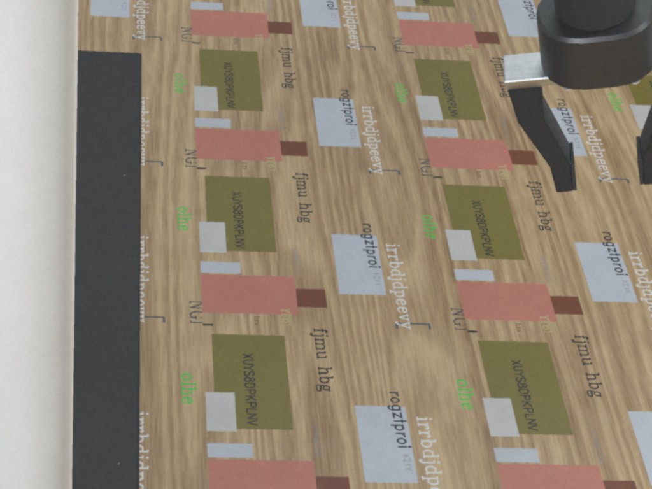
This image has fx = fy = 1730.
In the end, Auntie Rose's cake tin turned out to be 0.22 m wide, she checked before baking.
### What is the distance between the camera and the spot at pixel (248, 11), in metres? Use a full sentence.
The z-distance from the camera to the spot at pixel (248, 11) is 2.89 m.

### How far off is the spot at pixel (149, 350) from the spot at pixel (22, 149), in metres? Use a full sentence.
The distance from the spot at pixel (22, 149) to the spot at pixel (149, 350) is 1.63 m.

